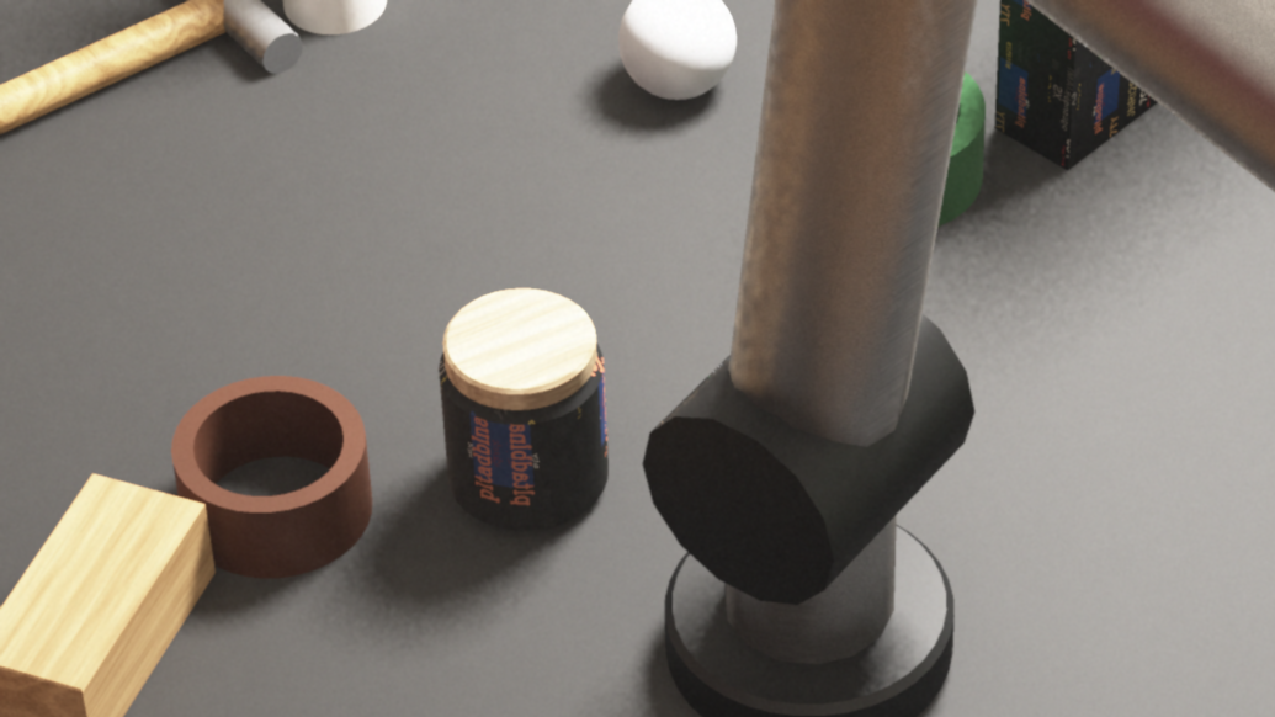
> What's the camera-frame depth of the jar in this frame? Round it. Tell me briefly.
It's roughly 2 meters from the lens.
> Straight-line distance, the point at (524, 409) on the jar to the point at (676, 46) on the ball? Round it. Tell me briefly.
The distance is about 0.3 meters.
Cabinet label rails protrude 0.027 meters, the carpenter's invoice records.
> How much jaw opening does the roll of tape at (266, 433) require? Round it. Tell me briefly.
My estimate is 0.1 meters.
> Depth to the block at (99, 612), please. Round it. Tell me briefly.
2 meters or so.
